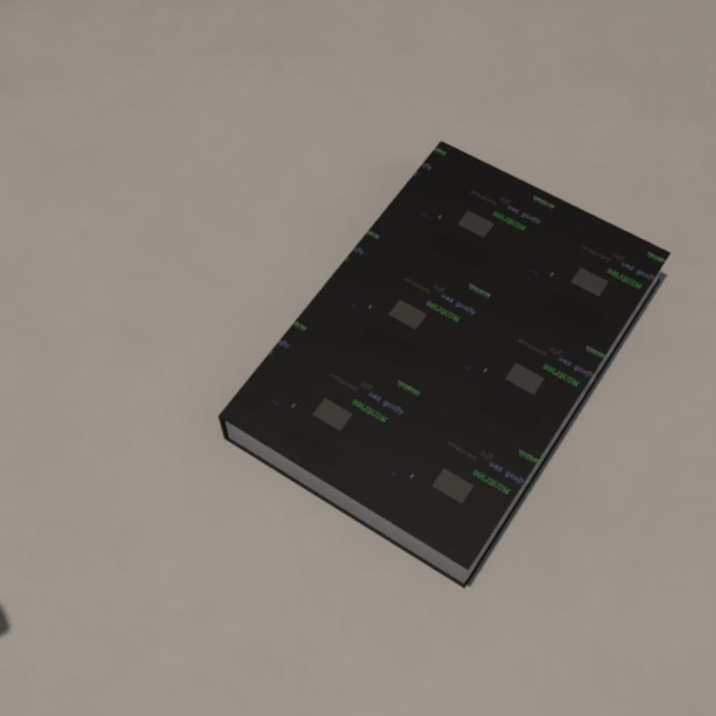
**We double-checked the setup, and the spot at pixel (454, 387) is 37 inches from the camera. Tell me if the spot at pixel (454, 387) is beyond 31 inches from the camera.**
Yes

